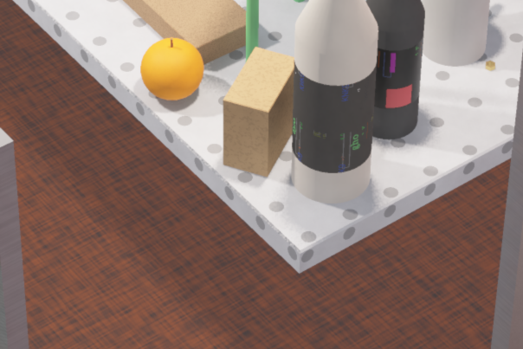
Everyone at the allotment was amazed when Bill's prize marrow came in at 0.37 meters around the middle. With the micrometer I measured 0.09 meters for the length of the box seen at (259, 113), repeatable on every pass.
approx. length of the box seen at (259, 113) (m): 0.09
